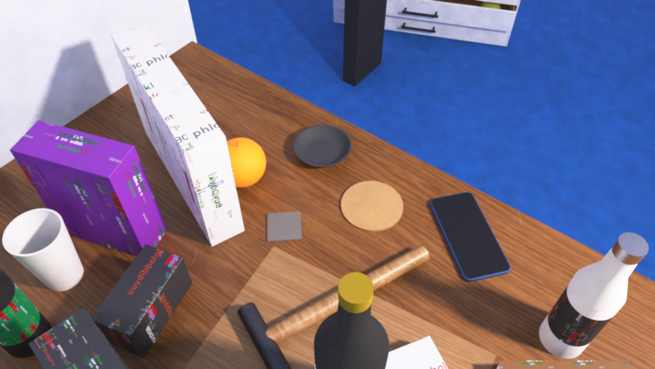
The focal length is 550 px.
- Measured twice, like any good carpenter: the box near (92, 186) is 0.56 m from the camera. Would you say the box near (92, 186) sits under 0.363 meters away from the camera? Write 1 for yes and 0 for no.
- 0
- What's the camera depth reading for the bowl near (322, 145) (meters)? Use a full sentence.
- The camera is separated from the bowl near (322, 145) by 0.766 meters.
